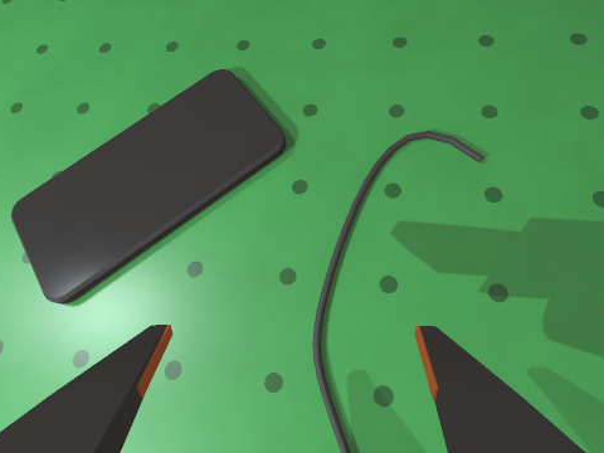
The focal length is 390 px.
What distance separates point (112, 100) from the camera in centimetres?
Roughly 26 centimetres from the viewpoint.
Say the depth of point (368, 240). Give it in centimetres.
Point (368, 240) sits about 19.9 centimetres away.
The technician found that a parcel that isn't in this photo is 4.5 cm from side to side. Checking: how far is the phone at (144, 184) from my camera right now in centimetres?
About 22.3 centimetres from the camera.
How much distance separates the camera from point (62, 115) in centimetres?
26.2 centimetres.
